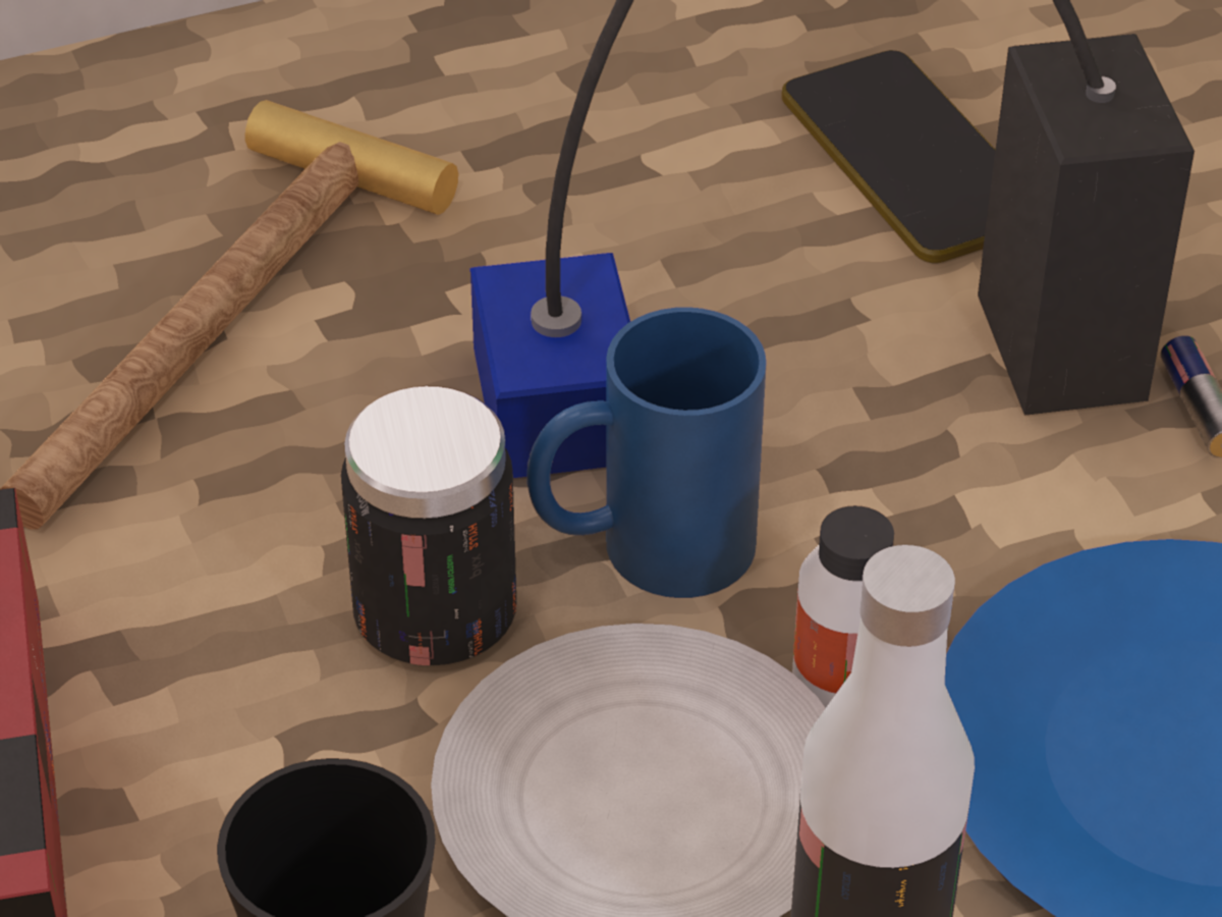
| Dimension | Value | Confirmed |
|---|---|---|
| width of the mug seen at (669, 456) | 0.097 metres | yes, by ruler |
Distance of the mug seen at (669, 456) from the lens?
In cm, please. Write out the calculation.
Real size ~ 9.7 cm (from the question)
Endpoints: (534, 444), (761, 456)
Size in the image = sqrt((761 - 534)**2 + (456 - 444)**2) = 227 px
Focal length ~ 2840 px
Depth = focal length * real size / size in the image = 2840 * 9.7 / 227 = 121.4 cm
